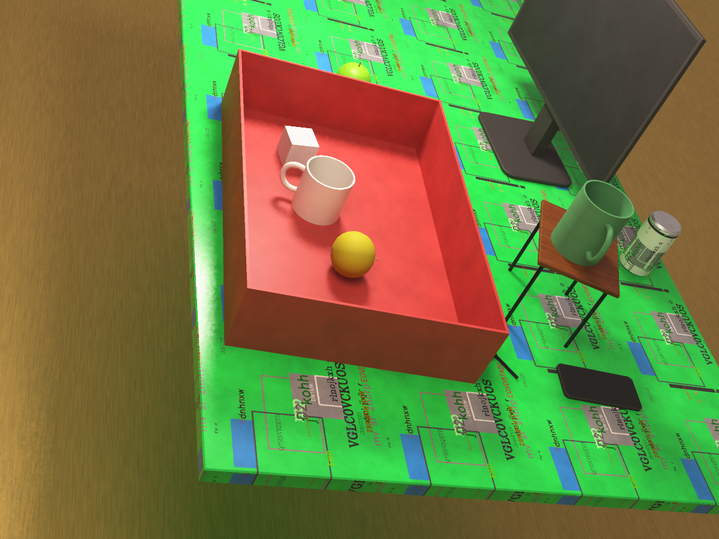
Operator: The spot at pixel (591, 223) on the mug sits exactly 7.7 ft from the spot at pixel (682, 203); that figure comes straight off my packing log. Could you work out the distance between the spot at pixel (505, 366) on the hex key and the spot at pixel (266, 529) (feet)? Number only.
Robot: 2.4
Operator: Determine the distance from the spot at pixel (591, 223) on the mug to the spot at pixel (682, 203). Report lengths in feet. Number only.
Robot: 7.7
